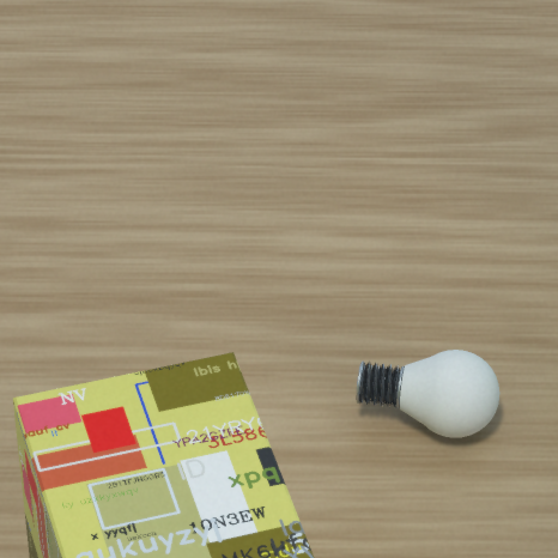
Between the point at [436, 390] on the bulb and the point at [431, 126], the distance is 0.15 m.
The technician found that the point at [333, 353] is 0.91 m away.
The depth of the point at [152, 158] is 0.98 m.
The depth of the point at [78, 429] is 0.76 m.
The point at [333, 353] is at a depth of 0.91 m.
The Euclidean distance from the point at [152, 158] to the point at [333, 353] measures 0.12 m.
